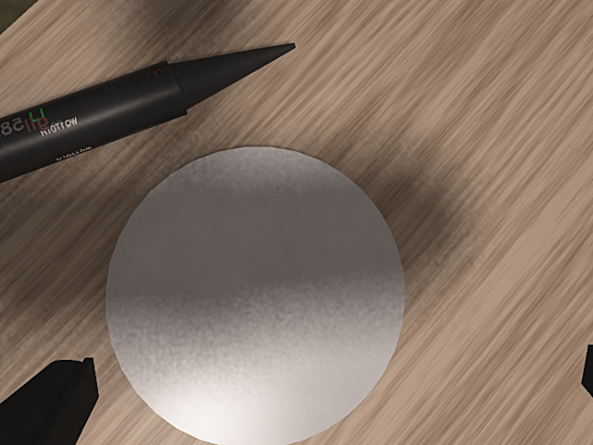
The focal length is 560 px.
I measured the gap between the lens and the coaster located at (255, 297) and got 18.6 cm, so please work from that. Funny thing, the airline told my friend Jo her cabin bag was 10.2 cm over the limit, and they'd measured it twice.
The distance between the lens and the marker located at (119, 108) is 16.8 cm.
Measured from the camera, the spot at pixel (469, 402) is 20.2 cm away.
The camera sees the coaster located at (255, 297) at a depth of 18.6 cm.
